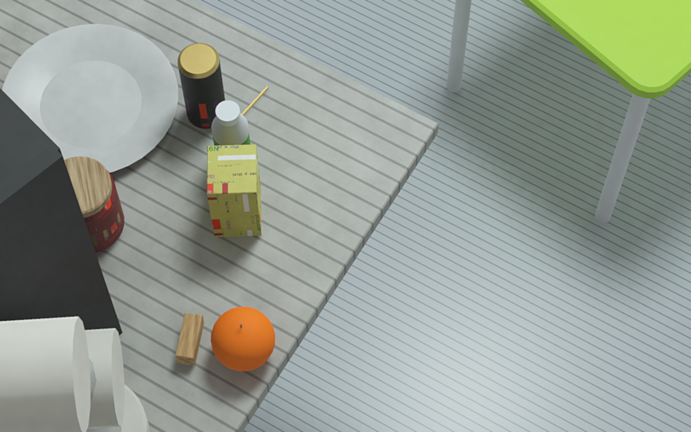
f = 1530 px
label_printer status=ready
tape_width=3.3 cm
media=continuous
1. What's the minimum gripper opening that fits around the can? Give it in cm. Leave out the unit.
5
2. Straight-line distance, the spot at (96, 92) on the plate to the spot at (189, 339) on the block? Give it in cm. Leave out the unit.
39
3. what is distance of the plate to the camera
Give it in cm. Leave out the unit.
206
